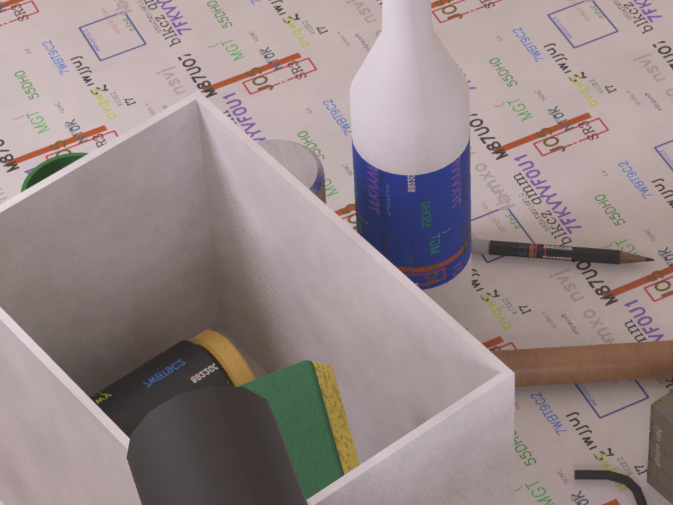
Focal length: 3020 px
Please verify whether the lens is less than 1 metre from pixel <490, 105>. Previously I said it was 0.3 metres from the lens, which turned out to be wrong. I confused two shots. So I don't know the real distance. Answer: no
